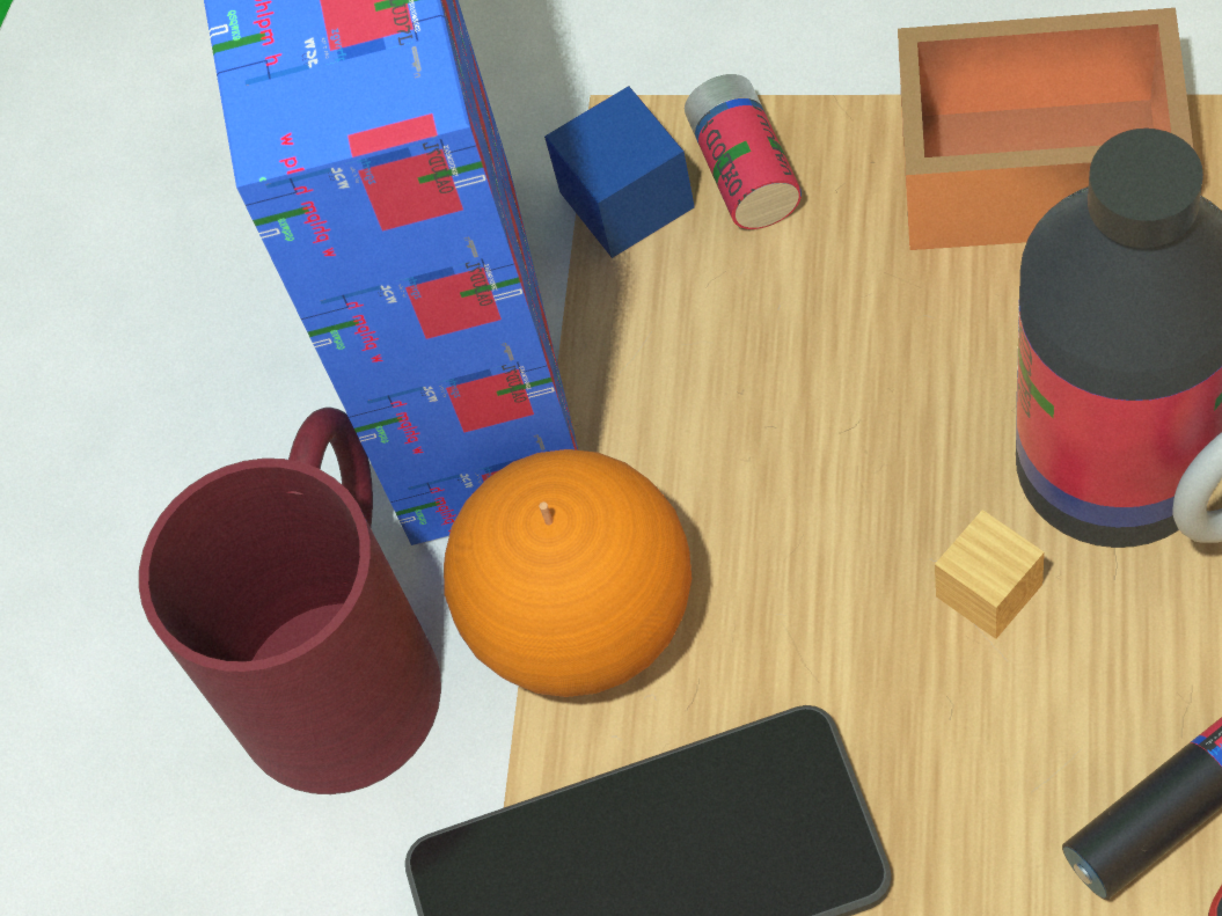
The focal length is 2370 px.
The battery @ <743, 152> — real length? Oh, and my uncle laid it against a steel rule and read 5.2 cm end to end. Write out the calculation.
Real span ≈ 5.2 cm, as given
So the length is 5.2 cm.
